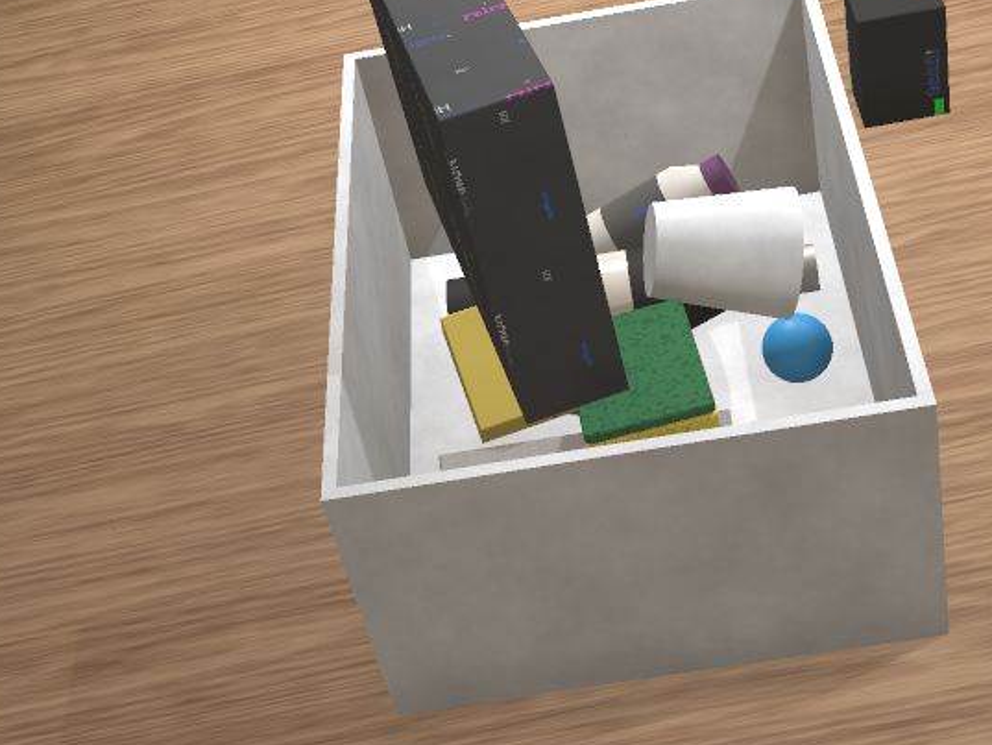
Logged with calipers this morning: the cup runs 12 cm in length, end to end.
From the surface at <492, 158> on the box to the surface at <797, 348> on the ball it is 41.7 cm.
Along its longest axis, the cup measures 12 cm.
